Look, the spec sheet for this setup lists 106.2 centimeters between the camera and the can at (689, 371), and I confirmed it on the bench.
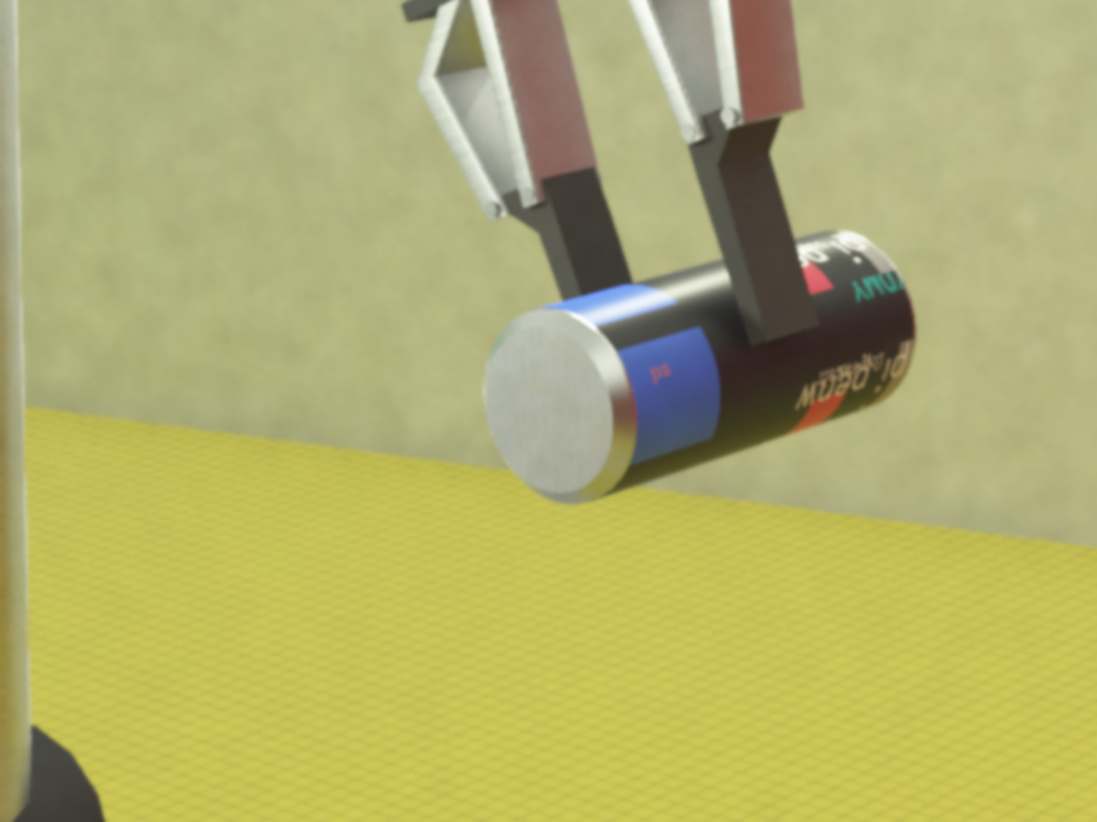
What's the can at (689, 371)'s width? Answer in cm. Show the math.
Depth ≈ 106.2 cm, as given
Edge pixels: (675, 273), (726, 456)
Apparent span = sqrt((726 - 675)^2 + (456 - 273)^2) = 190 px
Focal length ≈ 3750 px
Real span = depth * apparent span / focal length = 106.2 * 190 / 3750 = 5.4 cm
